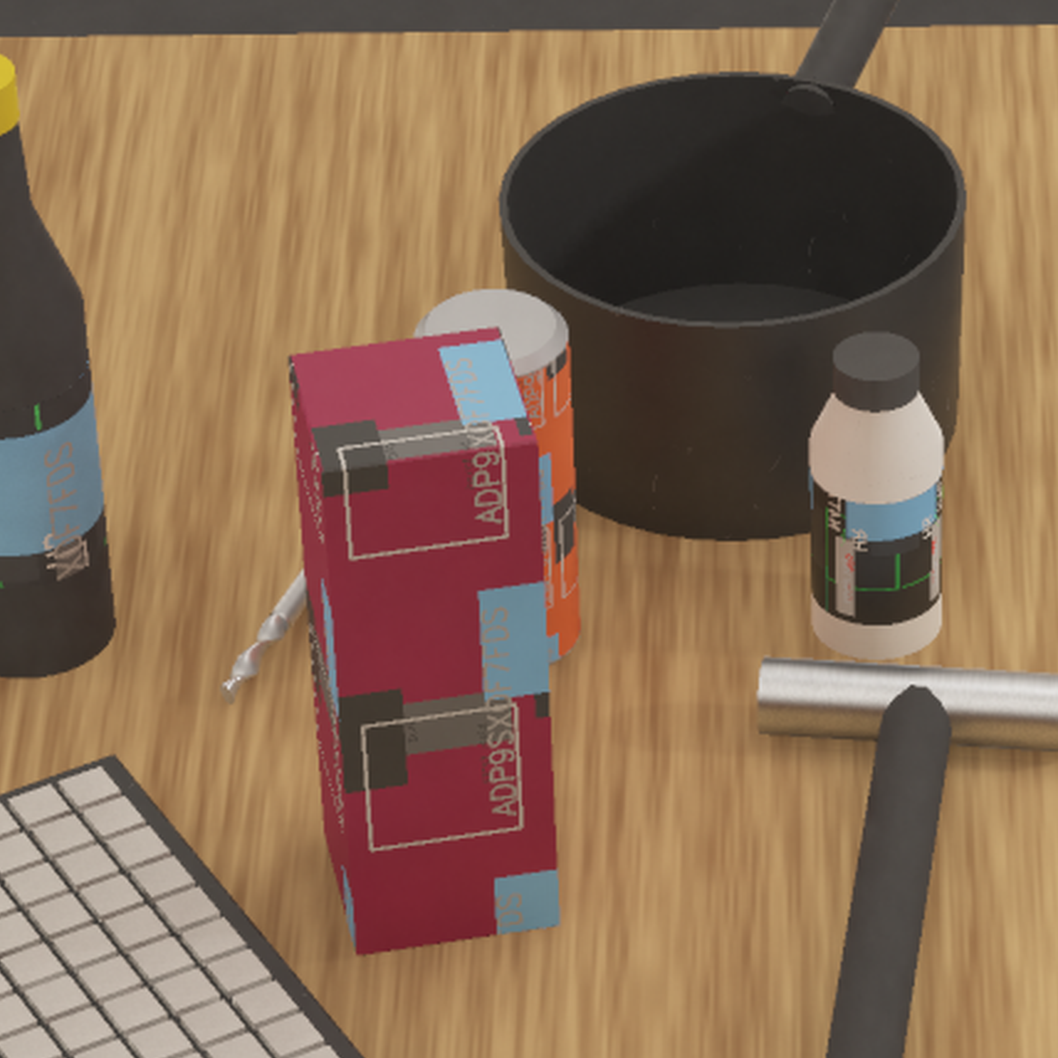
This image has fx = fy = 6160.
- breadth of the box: 0.07m.
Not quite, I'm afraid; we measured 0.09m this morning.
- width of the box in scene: 0.09m.
